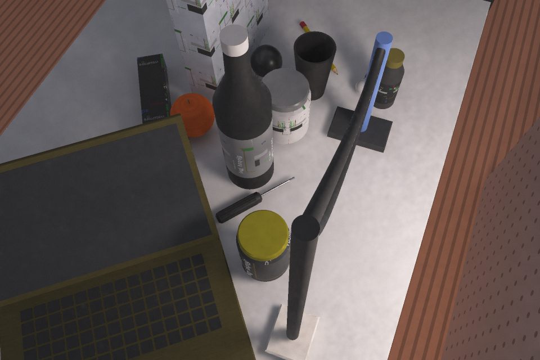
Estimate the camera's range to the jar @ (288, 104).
69.6 cm.
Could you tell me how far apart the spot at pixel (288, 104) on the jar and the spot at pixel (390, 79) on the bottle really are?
17.6 cm.
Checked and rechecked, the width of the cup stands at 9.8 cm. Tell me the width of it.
9.8 cm.
